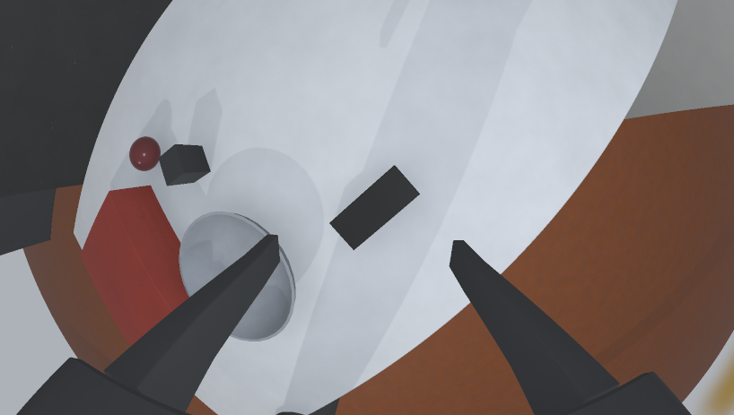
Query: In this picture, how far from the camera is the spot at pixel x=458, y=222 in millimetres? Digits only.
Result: 246
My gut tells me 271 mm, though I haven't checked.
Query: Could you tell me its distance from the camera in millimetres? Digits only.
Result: 246
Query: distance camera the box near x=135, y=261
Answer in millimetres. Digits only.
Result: 217
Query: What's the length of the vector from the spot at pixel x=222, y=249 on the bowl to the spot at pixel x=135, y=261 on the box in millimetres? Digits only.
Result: 106
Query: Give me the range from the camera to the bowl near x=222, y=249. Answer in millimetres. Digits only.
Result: 274
